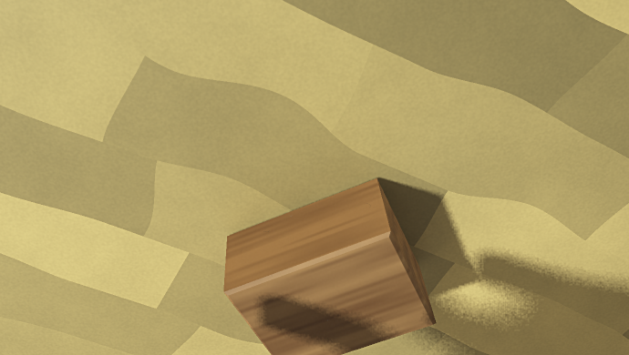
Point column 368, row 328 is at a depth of 0.157 m.
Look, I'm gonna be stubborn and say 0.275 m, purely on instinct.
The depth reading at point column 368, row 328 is 0.157 m.
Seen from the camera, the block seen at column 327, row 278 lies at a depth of 0.146 m.
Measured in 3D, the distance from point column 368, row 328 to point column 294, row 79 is 0.064 m.
